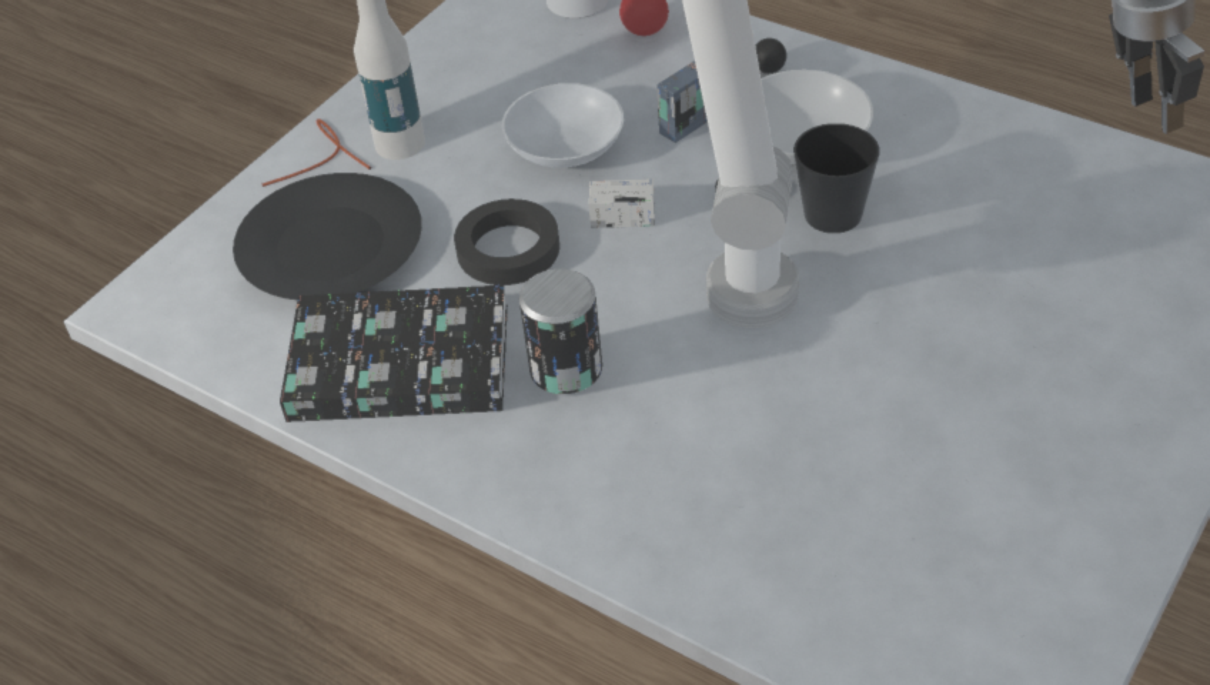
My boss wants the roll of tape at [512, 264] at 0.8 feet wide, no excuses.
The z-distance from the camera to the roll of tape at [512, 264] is 5.5 feet.
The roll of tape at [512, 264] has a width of 0.4 feet.
